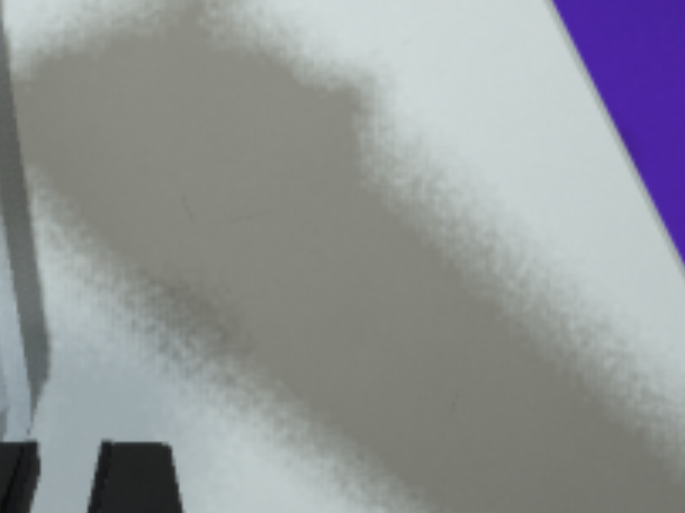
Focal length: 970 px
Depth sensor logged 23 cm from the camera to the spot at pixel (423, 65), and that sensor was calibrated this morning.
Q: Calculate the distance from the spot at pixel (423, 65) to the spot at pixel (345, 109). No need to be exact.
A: 2 cm
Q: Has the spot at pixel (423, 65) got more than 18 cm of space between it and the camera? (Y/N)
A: Y
